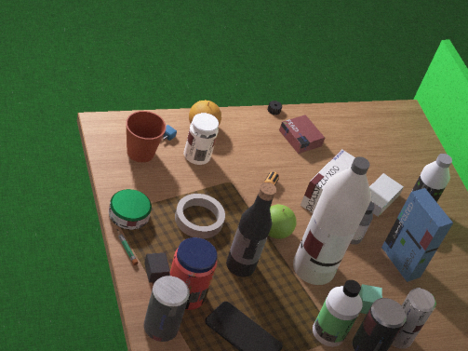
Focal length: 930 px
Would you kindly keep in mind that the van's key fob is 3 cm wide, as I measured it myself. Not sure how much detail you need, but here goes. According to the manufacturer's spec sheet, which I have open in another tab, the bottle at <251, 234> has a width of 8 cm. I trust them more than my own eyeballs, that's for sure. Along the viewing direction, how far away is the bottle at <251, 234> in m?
It's 2.43 metres away.

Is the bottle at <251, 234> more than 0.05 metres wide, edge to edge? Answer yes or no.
yes

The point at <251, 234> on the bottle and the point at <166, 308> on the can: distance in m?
I get 0.33 metres.

